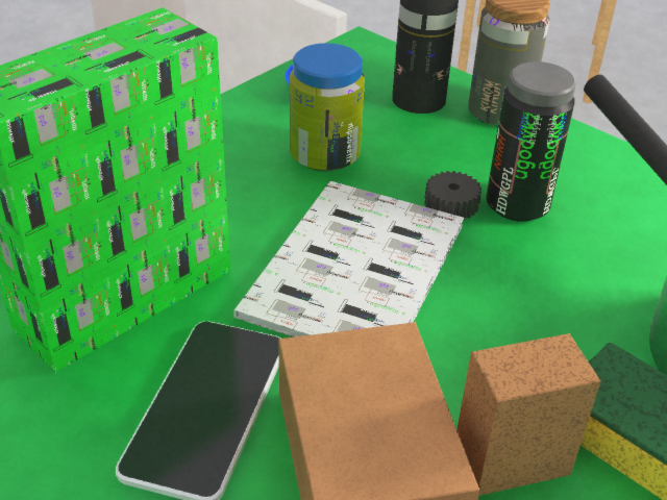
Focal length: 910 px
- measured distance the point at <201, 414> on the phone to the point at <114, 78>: 243 millimetres
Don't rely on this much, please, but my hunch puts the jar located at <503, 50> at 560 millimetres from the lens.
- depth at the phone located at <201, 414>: 657 millimetres
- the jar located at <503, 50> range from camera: 917 millimetres
